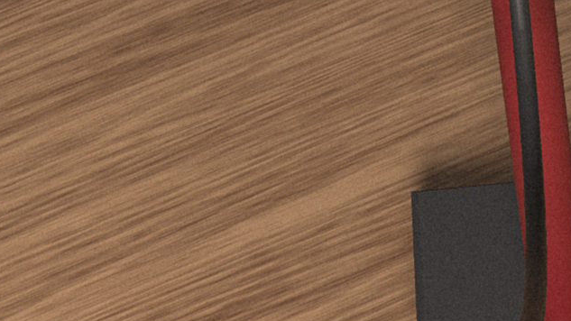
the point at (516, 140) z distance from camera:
0.797 meters.
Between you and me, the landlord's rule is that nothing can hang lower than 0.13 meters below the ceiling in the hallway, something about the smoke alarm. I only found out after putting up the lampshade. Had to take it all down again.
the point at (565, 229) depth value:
0.819 meters.
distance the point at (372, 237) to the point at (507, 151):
0.043 meters.
